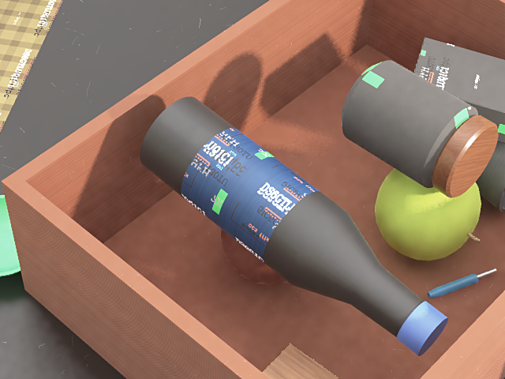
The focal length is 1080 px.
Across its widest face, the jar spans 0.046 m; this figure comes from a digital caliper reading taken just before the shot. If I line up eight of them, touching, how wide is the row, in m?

Going by the figure you gave, it's 0.368 m.

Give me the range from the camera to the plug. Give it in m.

Depth: 0.588 m.

